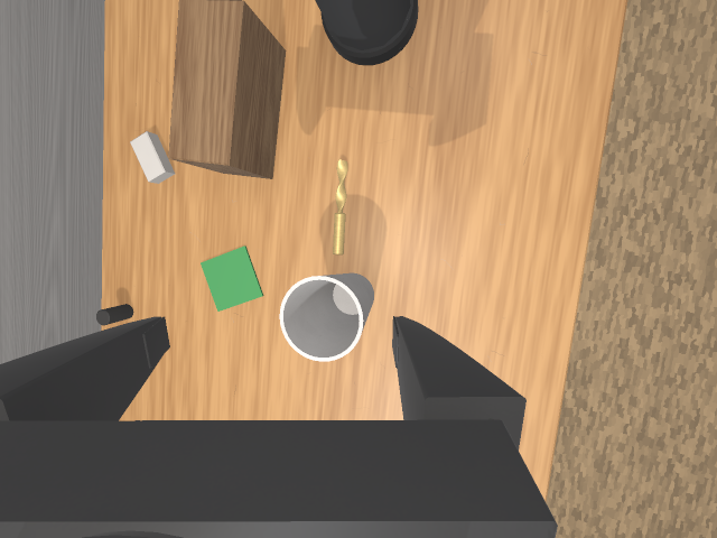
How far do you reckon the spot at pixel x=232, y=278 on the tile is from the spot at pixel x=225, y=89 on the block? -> About 7.7 in
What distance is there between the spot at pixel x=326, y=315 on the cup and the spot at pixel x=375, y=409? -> About 4.8 in
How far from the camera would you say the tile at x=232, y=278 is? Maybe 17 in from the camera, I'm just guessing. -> About 16.5 in
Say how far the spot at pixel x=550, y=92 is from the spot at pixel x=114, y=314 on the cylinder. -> About 19.7 in
